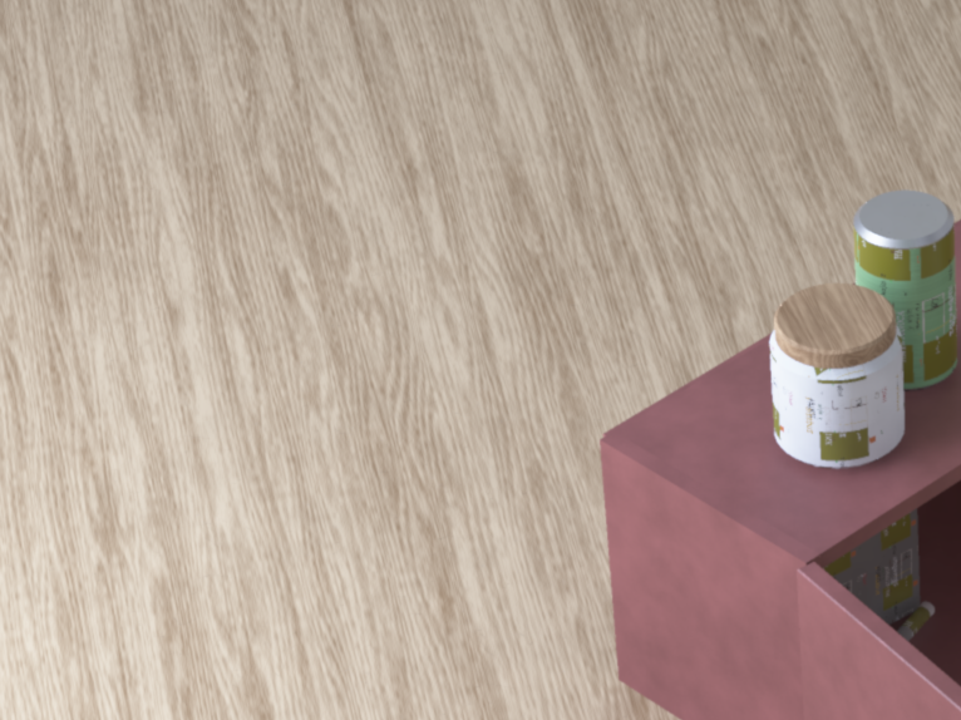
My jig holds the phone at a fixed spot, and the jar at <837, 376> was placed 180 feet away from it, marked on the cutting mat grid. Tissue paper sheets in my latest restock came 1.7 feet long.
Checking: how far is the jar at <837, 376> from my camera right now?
180 feet can't be right. It looks like about 10.1 feet.
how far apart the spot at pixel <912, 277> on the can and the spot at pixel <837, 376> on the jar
0.3 feet
